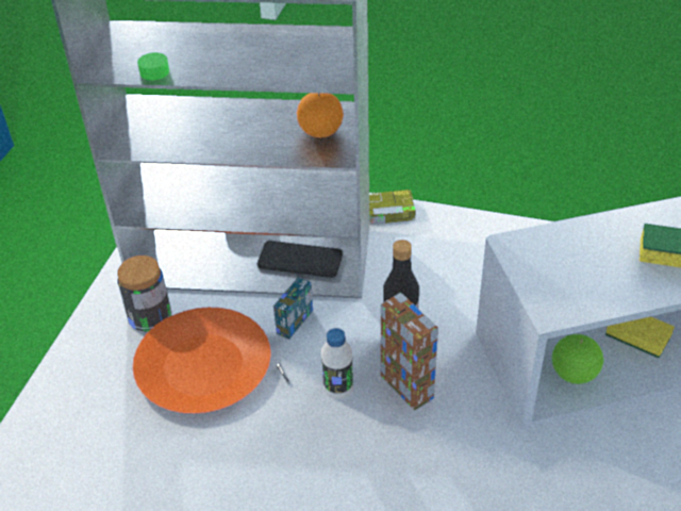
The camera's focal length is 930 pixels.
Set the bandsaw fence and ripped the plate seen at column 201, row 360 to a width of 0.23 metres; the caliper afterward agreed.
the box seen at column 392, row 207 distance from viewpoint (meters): 1.83
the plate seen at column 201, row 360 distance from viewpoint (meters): 1.59
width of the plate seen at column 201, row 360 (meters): 0.23
